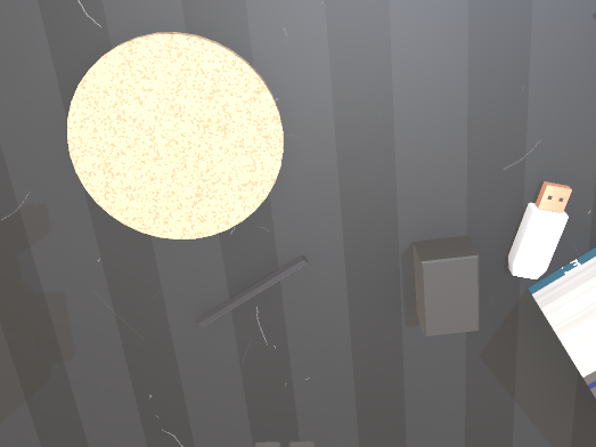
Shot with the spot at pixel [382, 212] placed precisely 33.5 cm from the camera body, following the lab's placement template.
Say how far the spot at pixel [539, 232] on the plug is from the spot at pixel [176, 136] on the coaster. approximately 17 cm
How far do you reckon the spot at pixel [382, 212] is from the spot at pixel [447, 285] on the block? approximately 4.4 cm
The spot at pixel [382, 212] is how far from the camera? 33.5 cm
